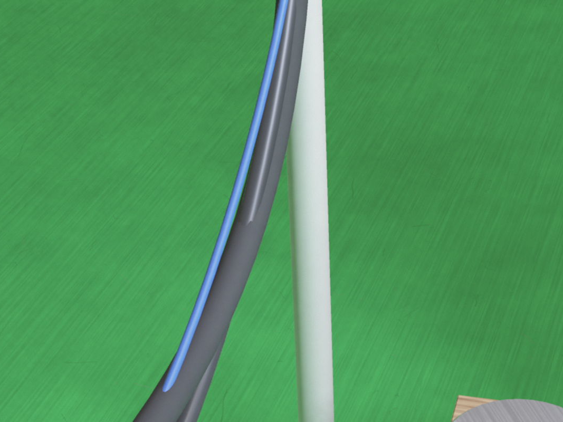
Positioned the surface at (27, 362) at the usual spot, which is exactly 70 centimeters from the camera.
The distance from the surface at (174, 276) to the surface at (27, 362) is 9.8 centimeters.
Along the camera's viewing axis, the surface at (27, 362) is 70 centimeters out.
